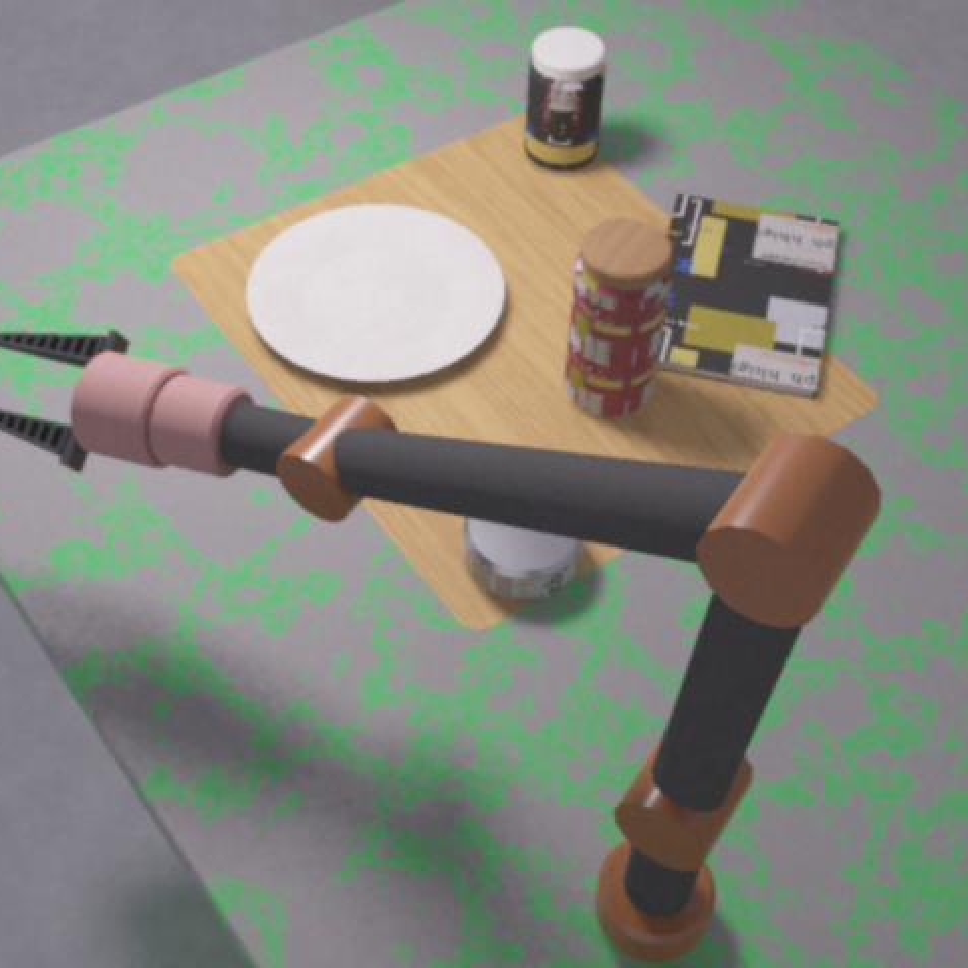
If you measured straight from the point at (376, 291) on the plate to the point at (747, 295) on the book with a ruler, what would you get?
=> 31 cm
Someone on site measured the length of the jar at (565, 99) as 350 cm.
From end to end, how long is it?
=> About 12 cm, going by the photo. Is 350 cm a typo?
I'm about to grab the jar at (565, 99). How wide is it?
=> 6 cm
